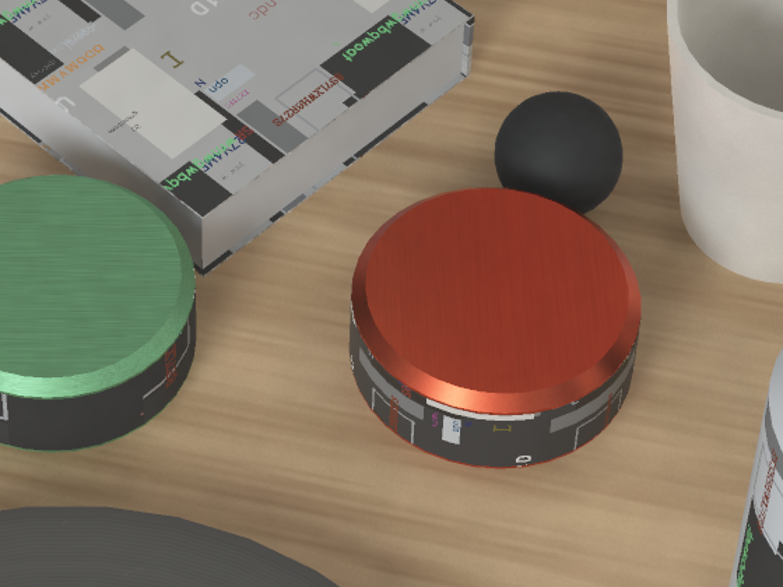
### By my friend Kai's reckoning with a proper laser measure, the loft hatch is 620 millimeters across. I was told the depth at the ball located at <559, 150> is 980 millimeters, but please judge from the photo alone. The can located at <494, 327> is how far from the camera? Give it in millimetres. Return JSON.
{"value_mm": 893}

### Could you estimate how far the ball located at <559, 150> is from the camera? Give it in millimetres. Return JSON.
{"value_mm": 939}

